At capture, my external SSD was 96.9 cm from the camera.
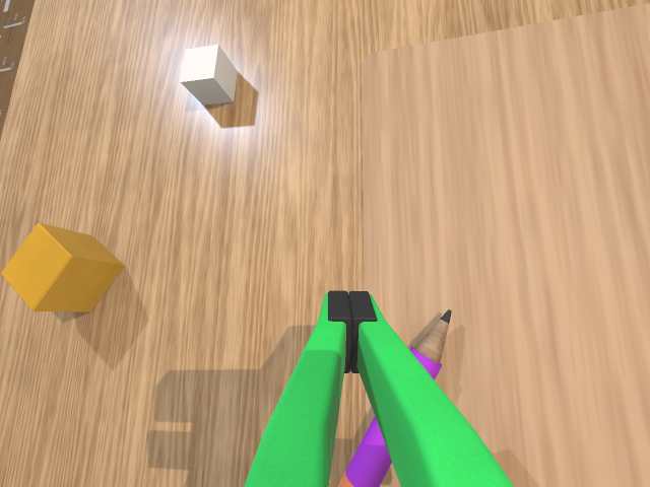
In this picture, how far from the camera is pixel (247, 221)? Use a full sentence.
The camera sees pixel (247, 221) at a depth of 24.3 cm.

